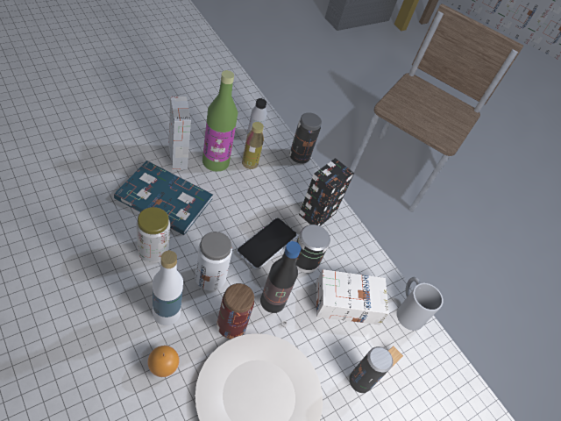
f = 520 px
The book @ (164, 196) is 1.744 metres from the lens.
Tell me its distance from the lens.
1.744 metres.
